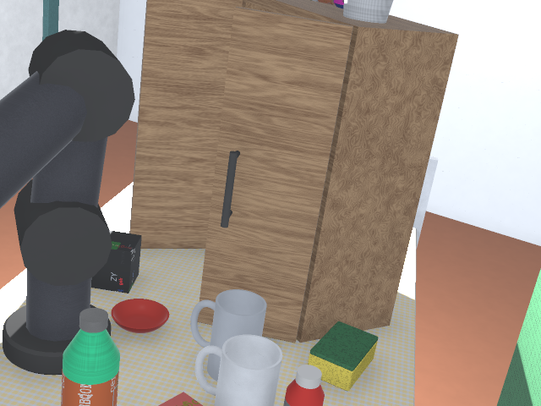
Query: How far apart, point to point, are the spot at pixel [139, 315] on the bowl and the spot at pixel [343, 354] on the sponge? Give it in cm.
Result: About 31.9 cm.
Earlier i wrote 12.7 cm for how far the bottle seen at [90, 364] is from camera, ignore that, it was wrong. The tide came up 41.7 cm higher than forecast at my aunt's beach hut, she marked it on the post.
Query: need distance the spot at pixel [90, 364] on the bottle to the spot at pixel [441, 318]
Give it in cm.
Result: About 208 cm.
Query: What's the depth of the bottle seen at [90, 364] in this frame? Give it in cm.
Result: About 74.1 cm.
